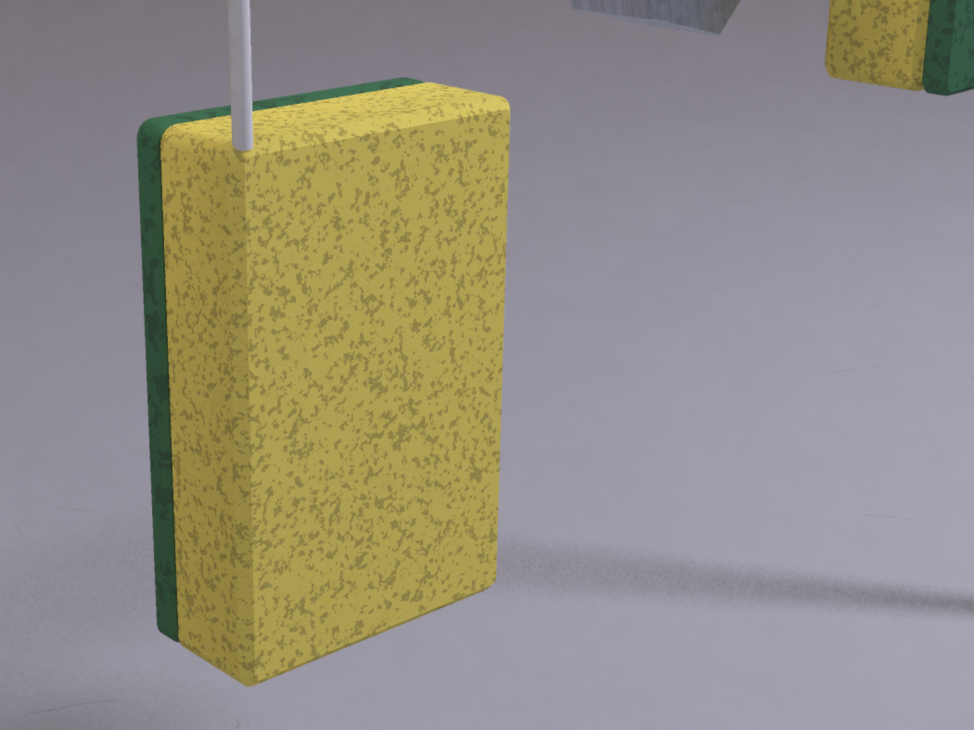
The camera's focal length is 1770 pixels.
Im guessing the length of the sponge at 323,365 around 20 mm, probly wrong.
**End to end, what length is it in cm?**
10.1 centimetres.

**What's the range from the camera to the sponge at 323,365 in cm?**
30.1 centimetres.

